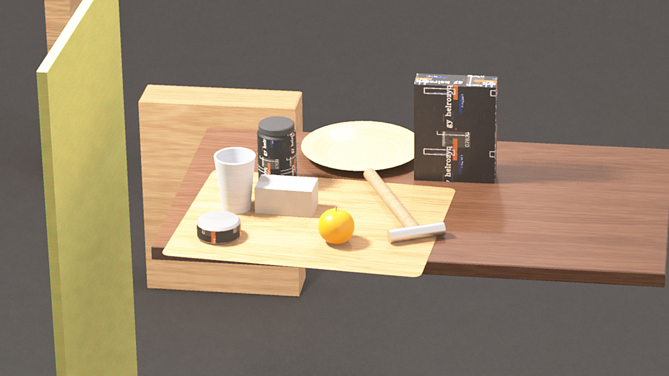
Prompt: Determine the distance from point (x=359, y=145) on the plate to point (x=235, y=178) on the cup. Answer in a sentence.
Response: They're about 0.41 m apart.

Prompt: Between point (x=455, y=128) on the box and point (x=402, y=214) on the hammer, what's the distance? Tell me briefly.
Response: Roughly 0.25 m.

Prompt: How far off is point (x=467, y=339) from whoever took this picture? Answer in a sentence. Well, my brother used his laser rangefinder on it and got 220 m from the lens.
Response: 220 m can't be right. It looks like about 6.51 m.

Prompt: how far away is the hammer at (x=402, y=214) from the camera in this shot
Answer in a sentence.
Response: It's 4.97 m away.

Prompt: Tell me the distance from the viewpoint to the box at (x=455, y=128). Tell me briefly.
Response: Roughly 5.11 m from the viewpoint.

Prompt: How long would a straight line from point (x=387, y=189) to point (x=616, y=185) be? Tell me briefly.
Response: Approximately 0.47 m.

